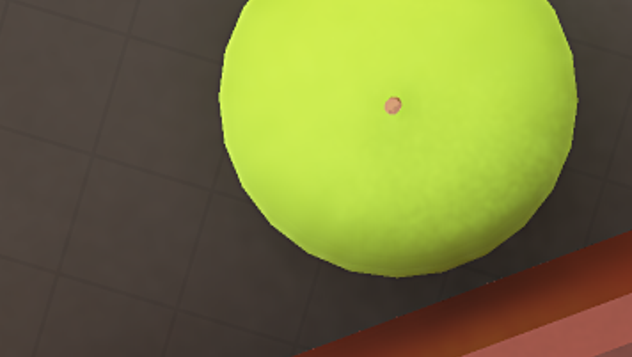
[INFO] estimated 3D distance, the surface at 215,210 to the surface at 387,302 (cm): 4
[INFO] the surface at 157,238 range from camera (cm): 40
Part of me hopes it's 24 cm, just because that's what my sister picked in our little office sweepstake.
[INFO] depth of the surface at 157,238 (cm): 40
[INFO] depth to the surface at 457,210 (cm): 34
